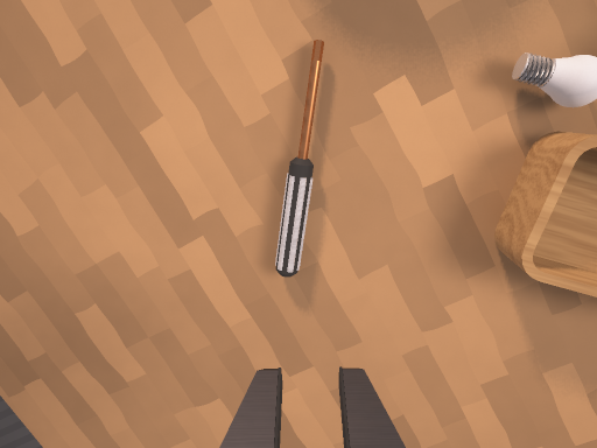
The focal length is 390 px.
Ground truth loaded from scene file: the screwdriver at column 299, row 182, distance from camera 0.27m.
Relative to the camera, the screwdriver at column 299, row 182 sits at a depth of 0.27m.
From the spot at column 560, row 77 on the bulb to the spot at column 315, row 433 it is 0.33m.
